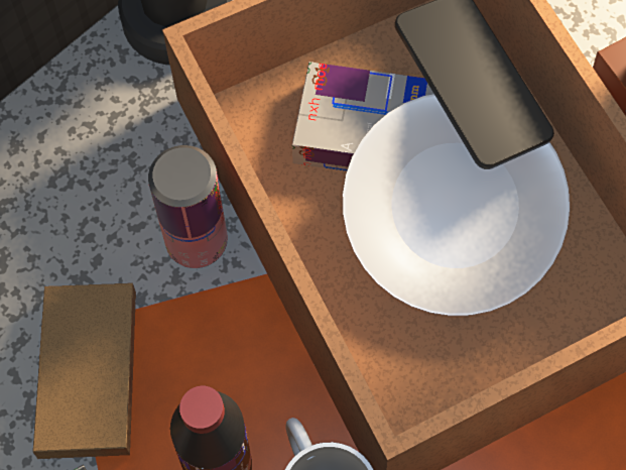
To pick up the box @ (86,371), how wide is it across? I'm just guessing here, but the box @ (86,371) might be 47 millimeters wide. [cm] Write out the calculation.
Depth ~ 116.6 cm
Endpoints: (38, 369), (133, 372)
Size in the image = sqrt((133 - 38)**2 + (372 - 369)**2) = 95 px
Focal length ~ 1460 px
Actual size = depth * size in the image / focal length = 116.6 * 95 / 1460 = 7.6 cm
